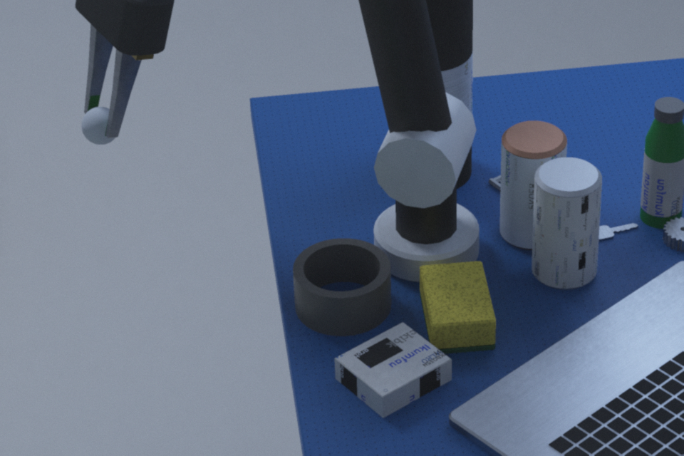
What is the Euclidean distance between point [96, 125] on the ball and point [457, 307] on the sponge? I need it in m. Approximately 0.43m
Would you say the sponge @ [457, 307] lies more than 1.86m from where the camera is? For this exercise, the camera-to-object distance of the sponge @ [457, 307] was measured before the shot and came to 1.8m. No
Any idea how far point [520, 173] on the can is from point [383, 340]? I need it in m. Approximately 0.22m
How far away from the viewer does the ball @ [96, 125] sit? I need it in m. Approximately 1.93m
